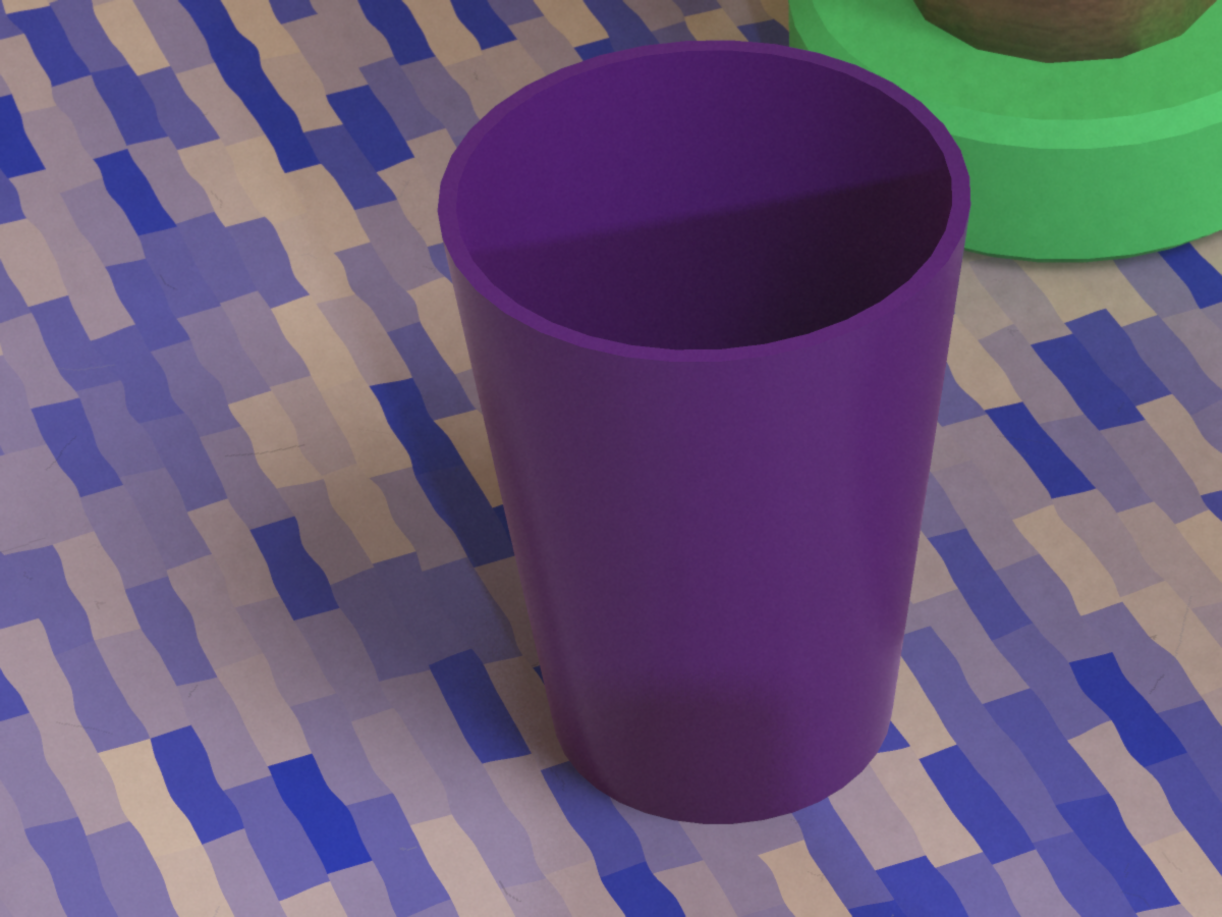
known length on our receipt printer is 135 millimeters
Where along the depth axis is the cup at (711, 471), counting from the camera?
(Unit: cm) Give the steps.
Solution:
Physical size ≈ 13.4 cm
Edges: (668, 42), (838, 789)
Size in the image = sqrt((838 - 668)^2 + (789 - 42)^2) = 766 px
Focal length ≈ 4620 px
Depth = focal length * physical size / size in the image = 4620 * 13.4 / 766 = 80.8 cm
